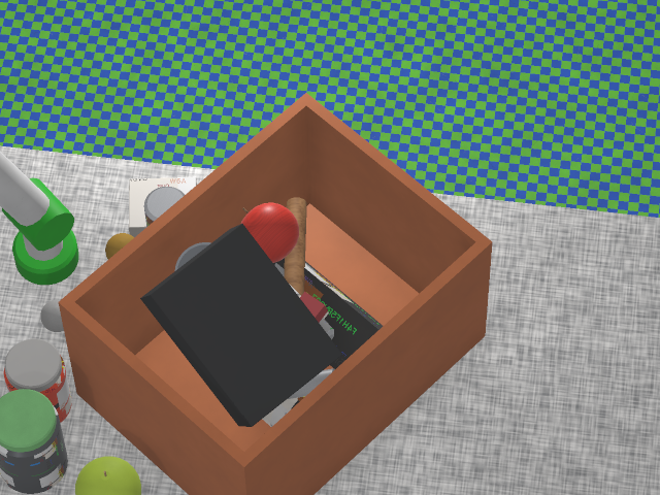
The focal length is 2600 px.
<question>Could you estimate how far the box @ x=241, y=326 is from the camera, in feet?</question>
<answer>9.4 ft</answer>
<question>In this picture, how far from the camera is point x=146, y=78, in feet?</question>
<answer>13.8 ft</answer>
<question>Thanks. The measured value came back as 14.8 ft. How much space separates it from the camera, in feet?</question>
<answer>14.8 ft</answer>
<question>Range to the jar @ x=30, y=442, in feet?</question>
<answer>10.4 ft</answer>
